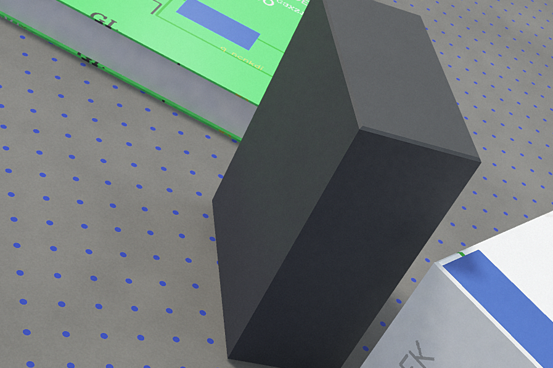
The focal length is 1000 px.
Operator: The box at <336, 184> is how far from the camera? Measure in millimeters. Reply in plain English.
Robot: That's 276 mm.
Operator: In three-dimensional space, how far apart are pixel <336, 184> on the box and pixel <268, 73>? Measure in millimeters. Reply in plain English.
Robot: 156 mm or so.
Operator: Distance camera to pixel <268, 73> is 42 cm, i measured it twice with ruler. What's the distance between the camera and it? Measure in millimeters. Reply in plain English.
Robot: The depth is 420 mm.
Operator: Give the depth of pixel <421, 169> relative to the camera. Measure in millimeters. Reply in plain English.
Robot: The camera is 273 mm from pixel <421, 169>.
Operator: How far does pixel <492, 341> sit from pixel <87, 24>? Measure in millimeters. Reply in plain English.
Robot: It comes to 215 mm.
